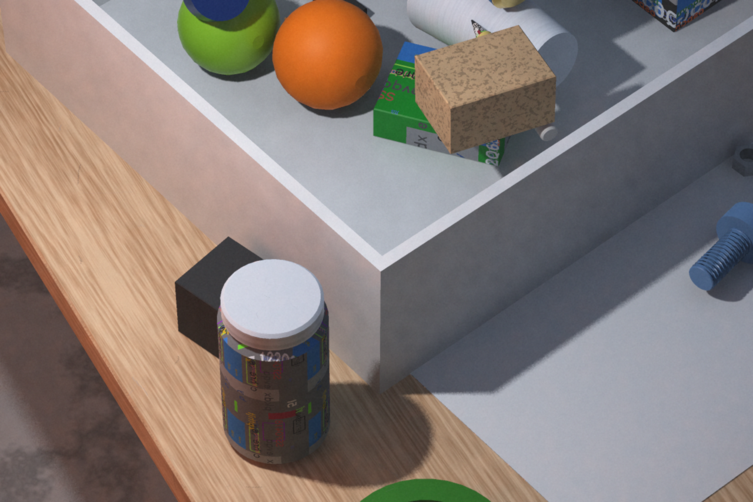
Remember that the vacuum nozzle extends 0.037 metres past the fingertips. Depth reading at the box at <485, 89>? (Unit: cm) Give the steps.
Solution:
True size ≈ 8.9 cm
Opposite edges: (420, 108), (550, 68)
Apparent size = √((550 − 420)² + (108 − 68)²) = 136 px
Focal length ≈ 2940 px
Depth = focal length × true size / apparent size = 2940 × 8.9 / 136 = 192.4 cm
